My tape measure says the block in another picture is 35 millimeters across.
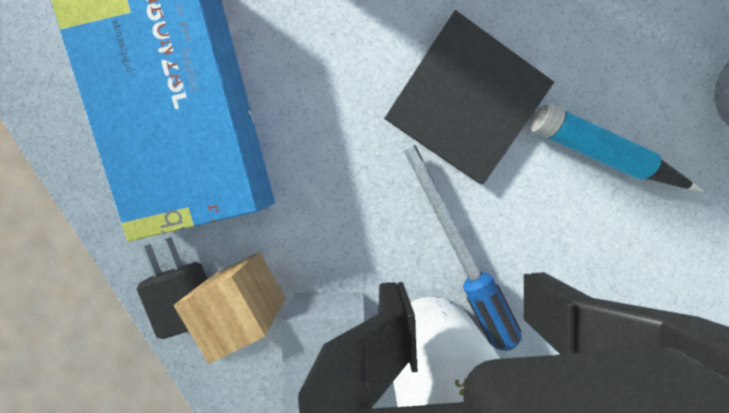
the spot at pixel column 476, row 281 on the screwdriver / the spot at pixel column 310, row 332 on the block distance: 95 millimeters.
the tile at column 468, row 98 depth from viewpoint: 195 millimeters.
